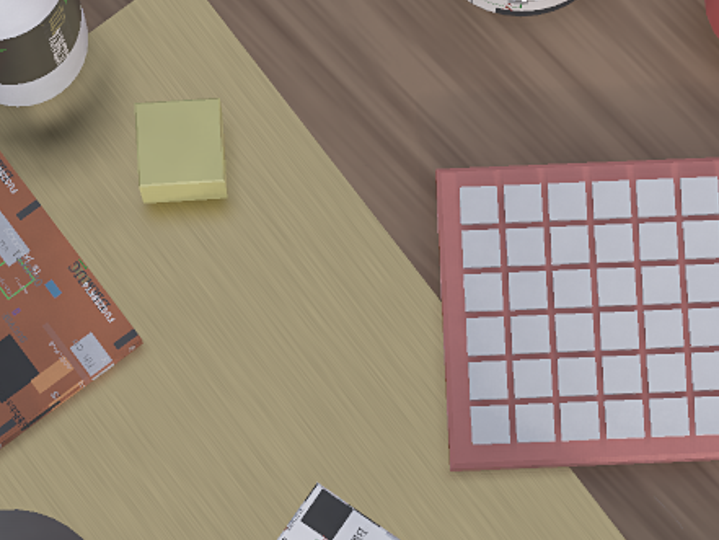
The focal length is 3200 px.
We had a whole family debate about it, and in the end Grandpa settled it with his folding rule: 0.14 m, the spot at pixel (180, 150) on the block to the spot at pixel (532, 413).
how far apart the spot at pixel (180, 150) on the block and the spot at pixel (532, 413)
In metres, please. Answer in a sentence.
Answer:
It comes to 0.14 m.
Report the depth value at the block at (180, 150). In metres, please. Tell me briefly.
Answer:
Depth: 1.02 m.
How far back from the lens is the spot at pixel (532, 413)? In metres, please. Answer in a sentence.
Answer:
It's 1.02 m away.
